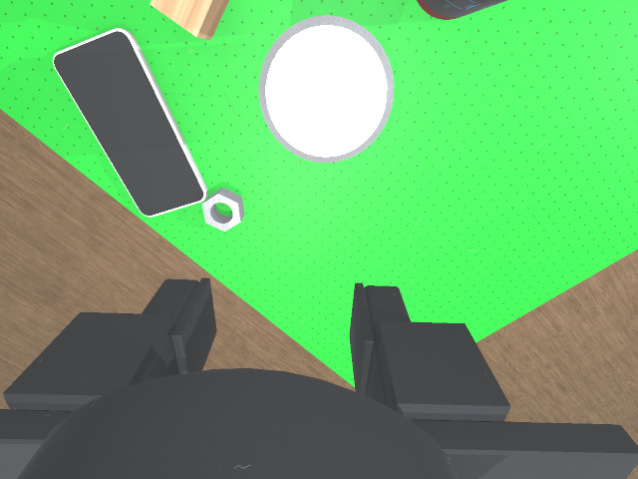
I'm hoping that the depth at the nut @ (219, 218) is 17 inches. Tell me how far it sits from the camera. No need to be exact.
12 inches.
